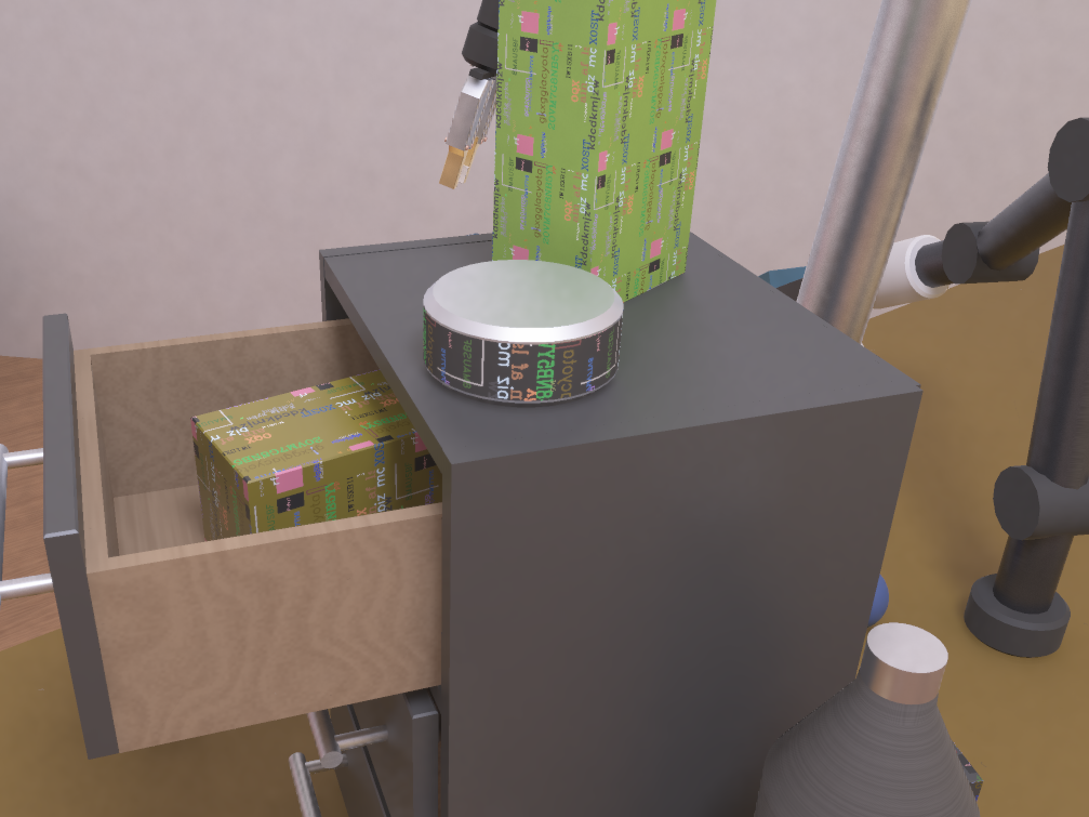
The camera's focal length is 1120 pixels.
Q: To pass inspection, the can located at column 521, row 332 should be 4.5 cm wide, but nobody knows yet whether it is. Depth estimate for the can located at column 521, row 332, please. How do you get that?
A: Actual size: about 8.1 cm
Edges: (423, 333), (621, 333)
Size in the image = 621 - 423 = 198 px
Depth = focal length * actual size / size in the image = 1120 * 8.1 / 198 = 45.8 cm
